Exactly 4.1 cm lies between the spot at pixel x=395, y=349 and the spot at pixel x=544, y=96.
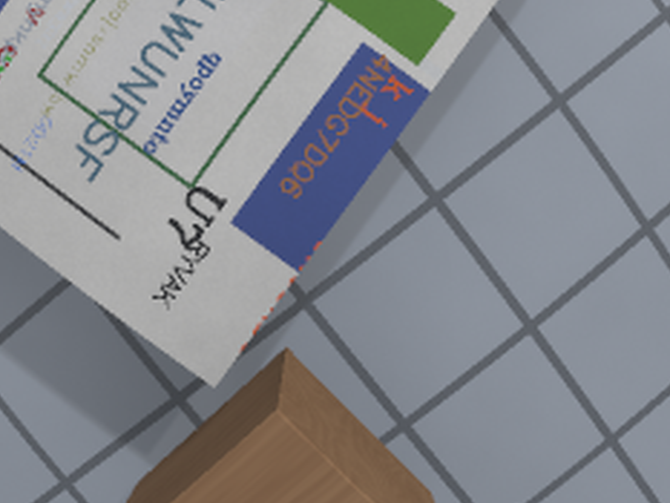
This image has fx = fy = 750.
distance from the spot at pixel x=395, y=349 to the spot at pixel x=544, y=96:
4.1 cm
